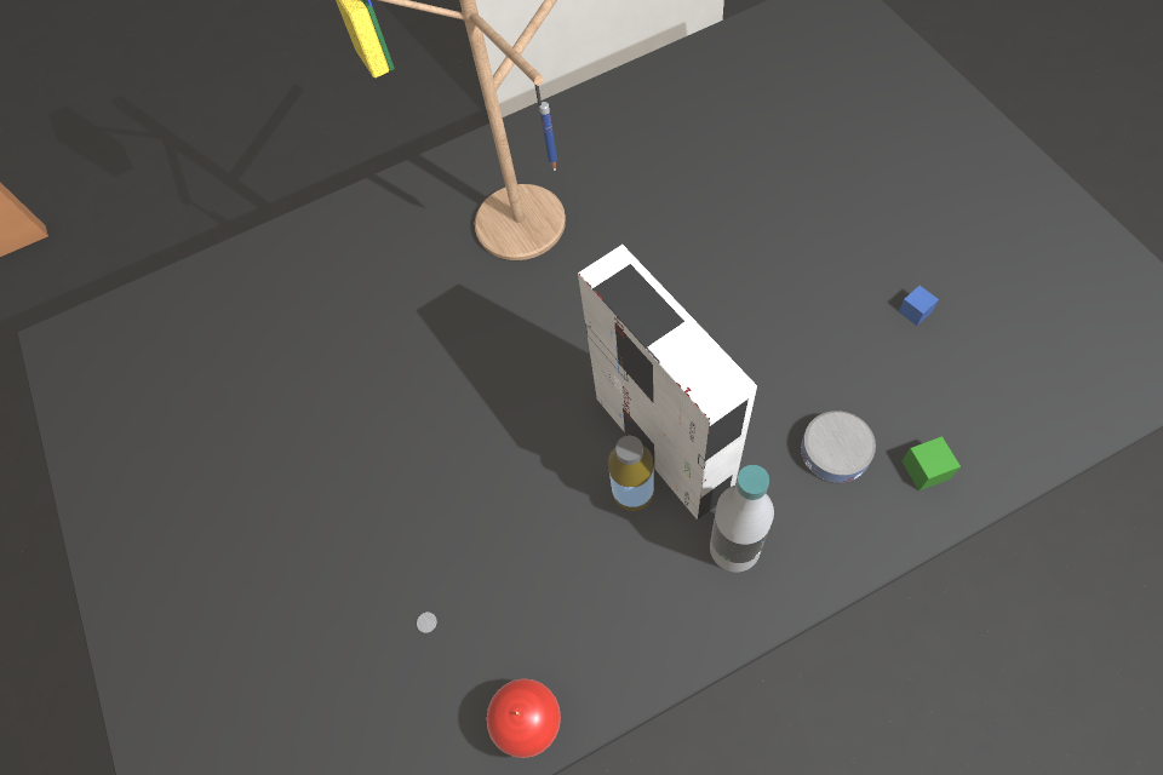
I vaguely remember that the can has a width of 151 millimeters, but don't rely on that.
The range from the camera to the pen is 907 millimeters.
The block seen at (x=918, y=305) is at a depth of 1109 millimeters.
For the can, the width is 82 millimeters.
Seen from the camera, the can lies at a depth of 1027 millimeters.
